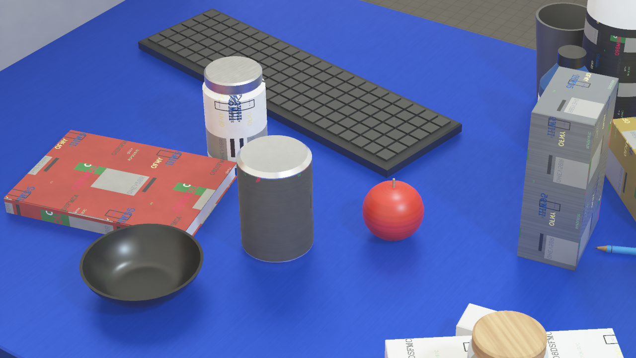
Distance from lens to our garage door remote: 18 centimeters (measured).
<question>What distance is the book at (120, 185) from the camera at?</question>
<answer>129.9 centimeters.</answer>
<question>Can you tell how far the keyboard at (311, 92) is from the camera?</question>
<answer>145.8 centimeters.</answer>
